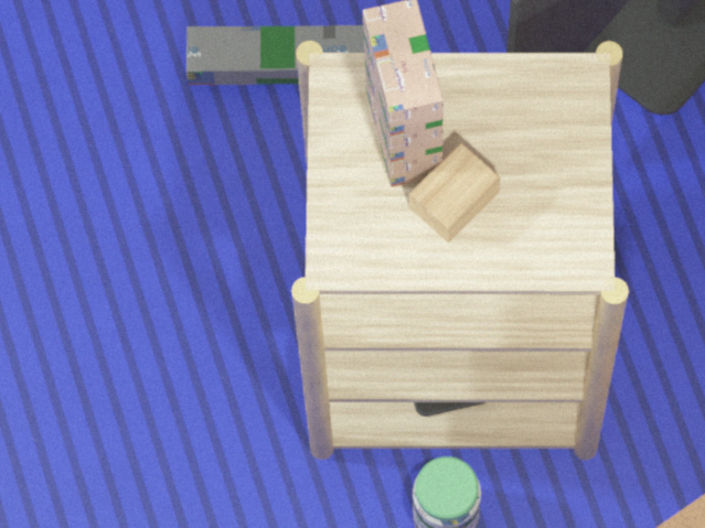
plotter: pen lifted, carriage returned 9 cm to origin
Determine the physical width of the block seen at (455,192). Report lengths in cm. 7 cm
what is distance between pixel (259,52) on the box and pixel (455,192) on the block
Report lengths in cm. 60 cm
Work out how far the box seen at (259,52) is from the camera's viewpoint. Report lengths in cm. 312 cm
